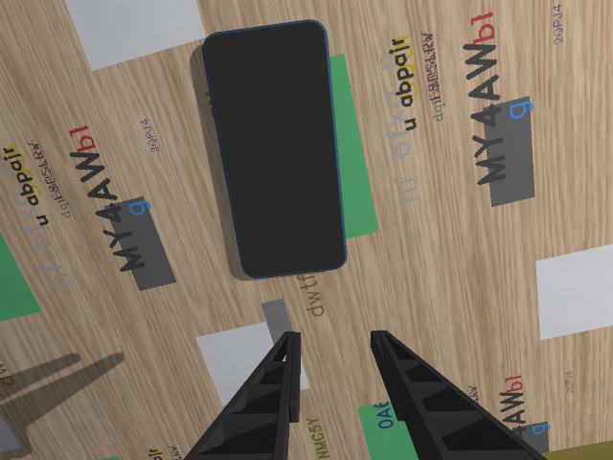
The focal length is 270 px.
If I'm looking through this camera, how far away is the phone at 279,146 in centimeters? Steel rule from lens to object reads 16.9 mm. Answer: Roughly 16.9cm. The 16.9 mm figure must have the wrong number or unit.
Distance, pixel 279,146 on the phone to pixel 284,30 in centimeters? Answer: approx. 6.5cm
